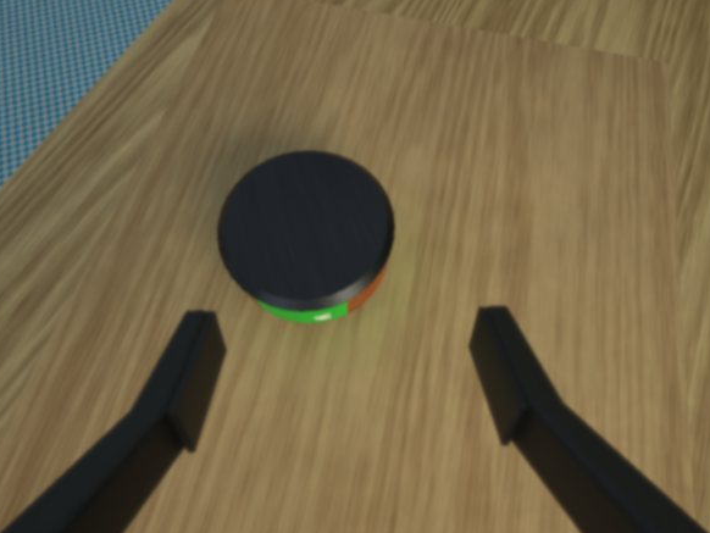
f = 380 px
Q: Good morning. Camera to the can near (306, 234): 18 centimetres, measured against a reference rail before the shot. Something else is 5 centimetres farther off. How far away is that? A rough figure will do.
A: It works out to 23 centimetres.
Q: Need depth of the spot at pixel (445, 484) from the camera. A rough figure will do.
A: The depth is 18 centimetres.
